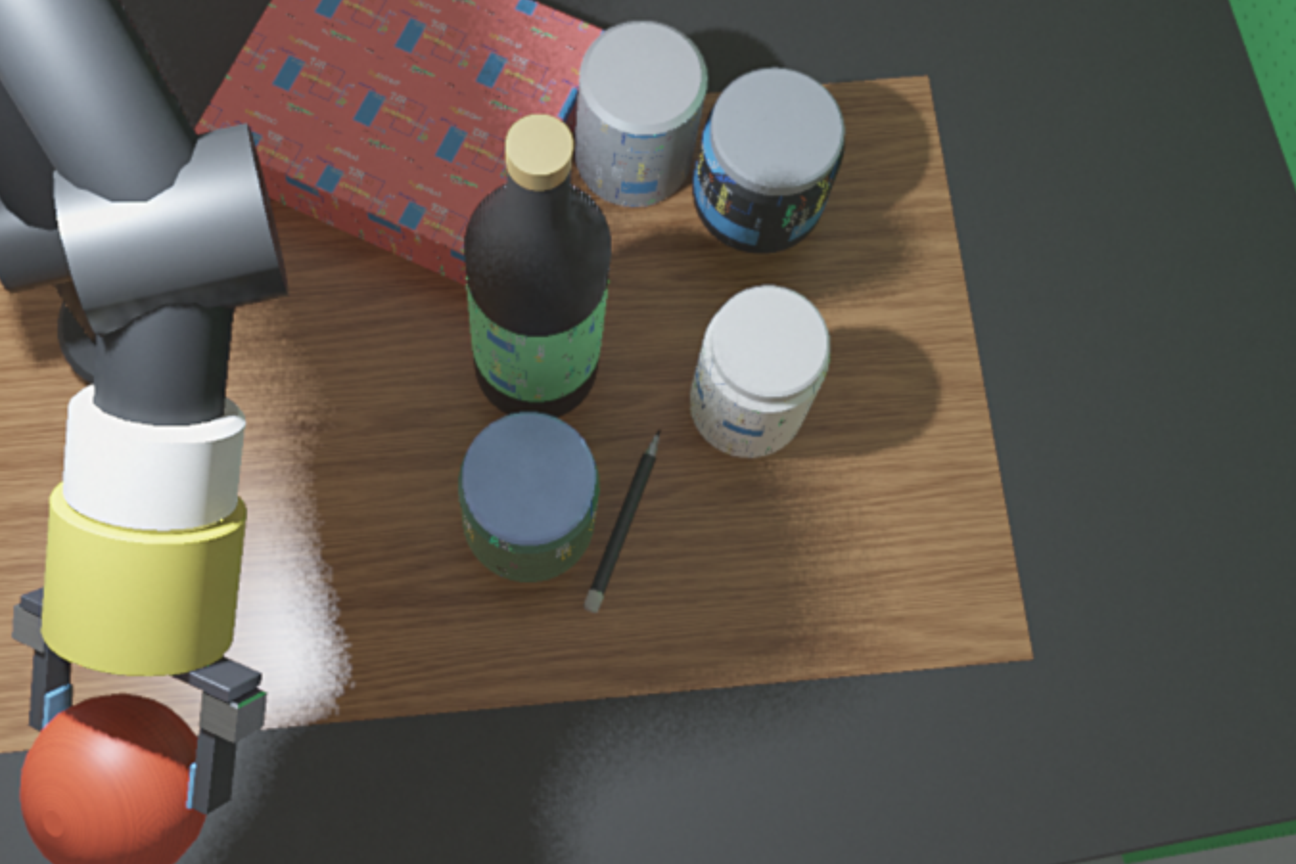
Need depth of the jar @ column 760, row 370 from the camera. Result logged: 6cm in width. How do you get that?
Actual span = 6.0 cm, as given
Opposite edges: (705, 345), (811, 398)
Apparent span = √((811 − 705)² + (398 − 345)²) = 119 px
Focal length ≈ 1760 px
Depth = focal length × actual span / apparent span = 1760 × 6.0 / 119 = 88.7 cm
